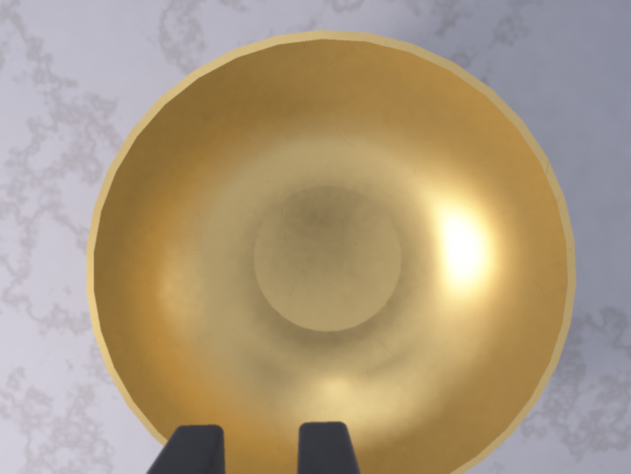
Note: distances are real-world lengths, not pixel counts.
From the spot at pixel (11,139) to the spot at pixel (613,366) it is 33 centimetres.
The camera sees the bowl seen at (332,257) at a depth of 23 centimetres.
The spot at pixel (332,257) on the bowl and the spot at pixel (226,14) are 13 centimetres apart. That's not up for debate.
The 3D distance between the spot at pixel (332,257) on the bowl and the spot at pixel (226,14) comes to 13 centimetres.
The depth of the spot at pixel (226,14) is 22 centimetres.
